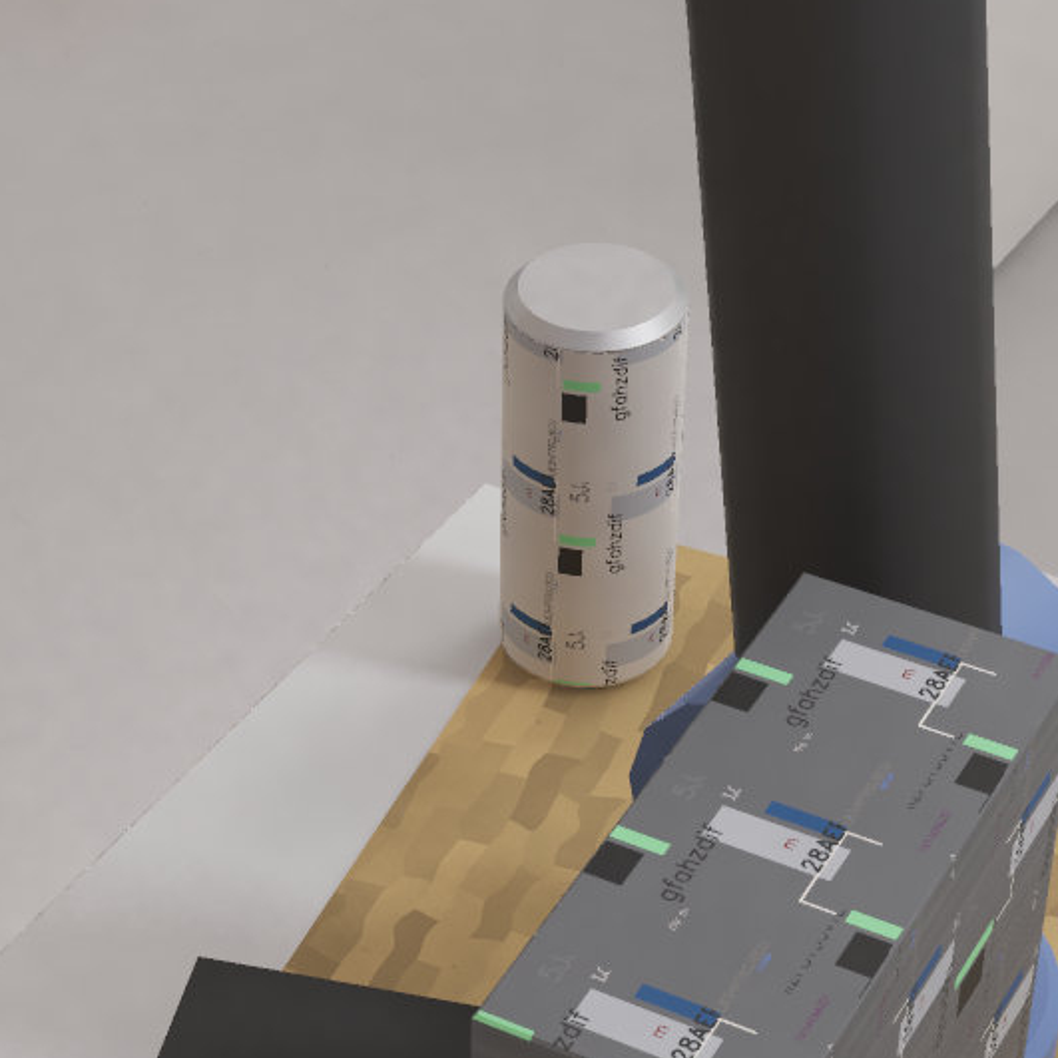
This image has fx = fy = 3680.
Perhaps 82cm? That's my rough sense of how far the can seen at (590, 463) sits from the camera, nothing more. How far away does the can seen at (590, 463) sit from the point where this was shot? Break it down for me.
Actual size: about 5.2 cm
Endpoints: (503, 465), (680, 467)
Size in pixels = sqrt((680 - 503)^2 + (467 - 465)^2) = 177 px
Depth = focal length * actual size / size in pixels = 3680 * 5.2 / 177 = 108.1 cm
